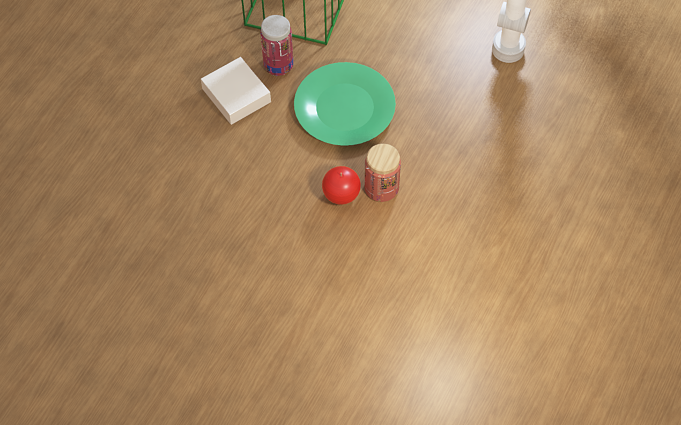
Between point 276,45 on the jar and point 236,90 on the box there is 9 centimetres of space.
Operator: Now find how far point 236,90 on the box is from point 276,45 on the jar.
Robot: 9 centimetres
